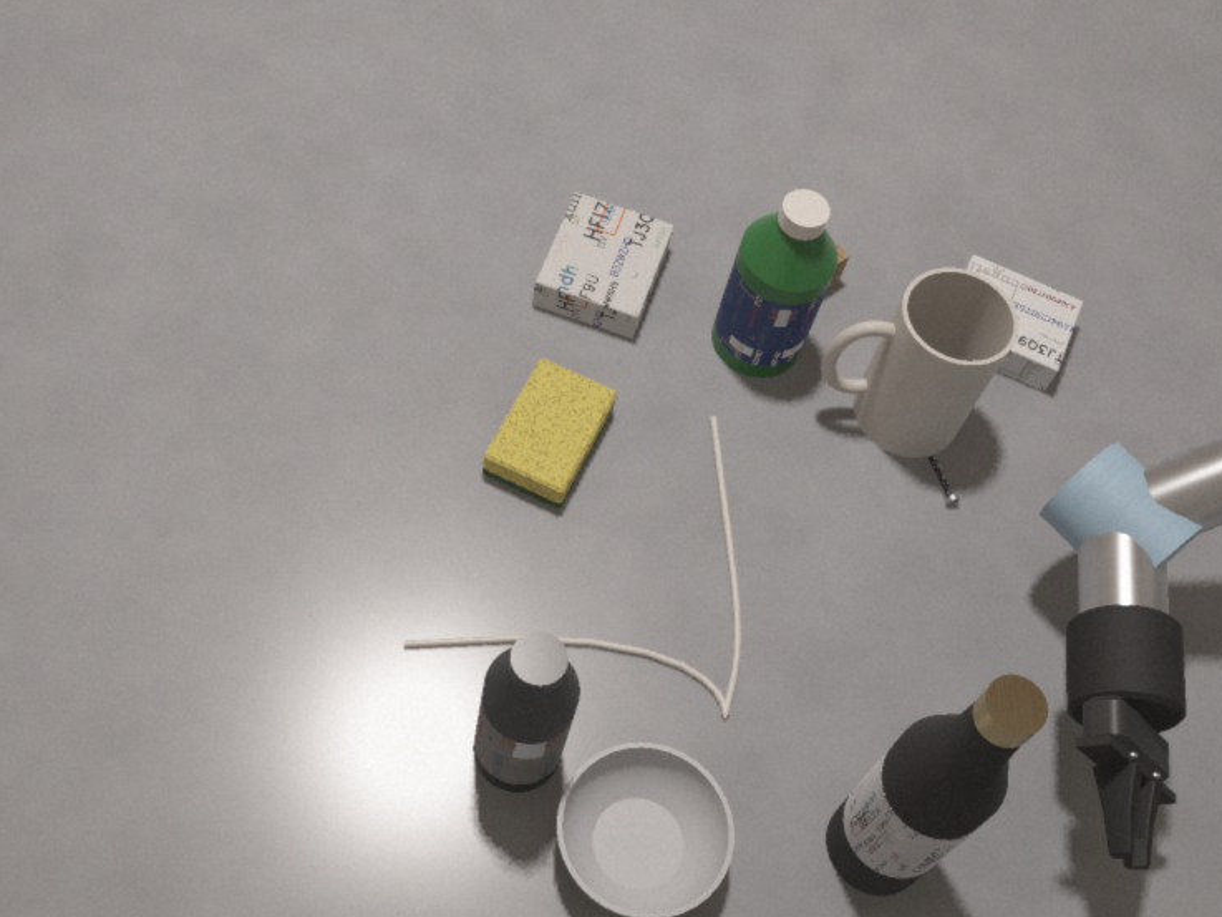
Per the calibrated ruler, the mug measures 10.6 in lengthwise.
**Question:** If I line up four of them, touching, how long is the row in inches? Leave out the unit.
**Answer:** 42.4

